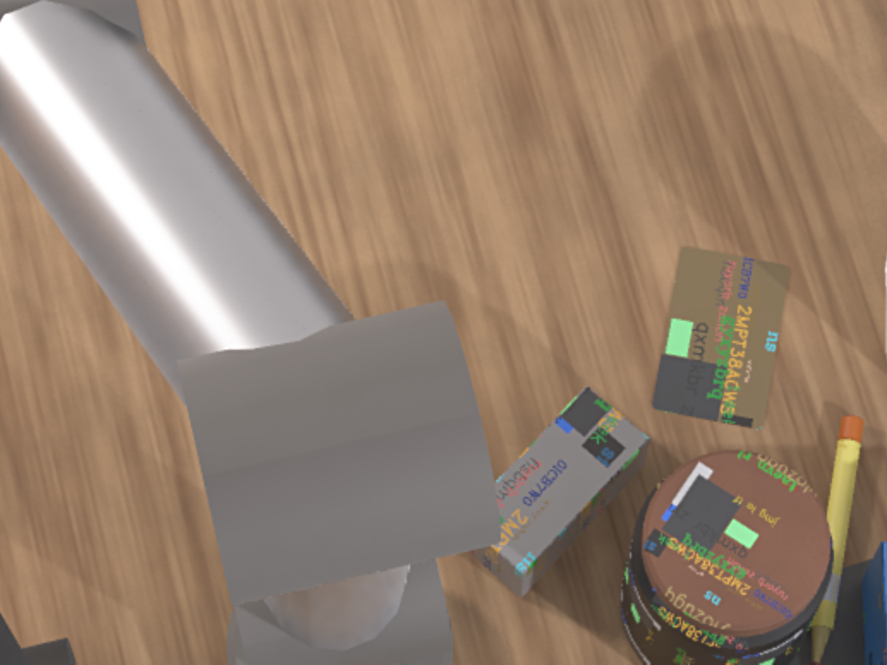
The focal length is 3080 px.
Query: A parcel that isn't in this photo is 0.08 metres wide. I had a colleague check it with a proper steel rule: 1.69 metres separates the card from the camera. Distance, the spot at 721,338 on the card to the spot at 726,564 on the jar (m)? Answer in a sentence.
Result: As the crow flies, the spot at 721,338 on the card to the spot at 726,564 on the jar is 0.22 metres.
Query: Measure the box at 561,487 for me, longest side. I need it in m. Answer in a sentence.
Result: The overall length of the box at 561,487 works out to 0.11 metres.
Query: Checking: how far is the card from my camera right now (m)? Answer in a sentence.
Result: The distance between the lens and the card is 1.69 metres.
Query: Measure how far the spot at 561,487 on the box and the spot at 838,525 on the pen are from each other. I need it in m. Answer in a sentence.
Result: Going straight from the spot at 561,487 on the box to the spot at 838,525 on the pen covers 0.15 metres.
